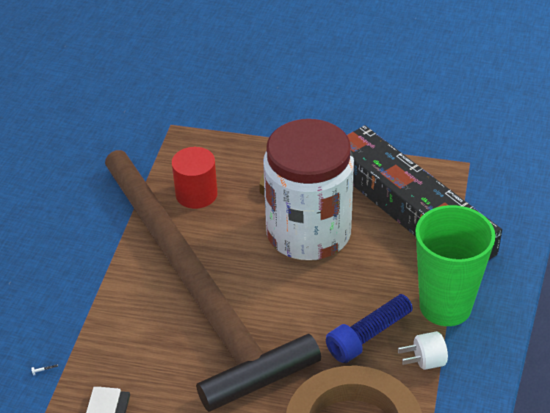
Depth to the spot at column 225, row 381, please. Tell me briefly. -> Maybe 0.948 m.
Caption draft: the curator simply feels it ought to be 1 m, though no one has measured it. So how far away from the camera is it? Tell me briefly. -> 0.948 m from the camera.
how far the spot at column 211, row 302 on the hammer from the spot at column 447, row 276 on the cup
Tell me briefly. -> ~0.215 m
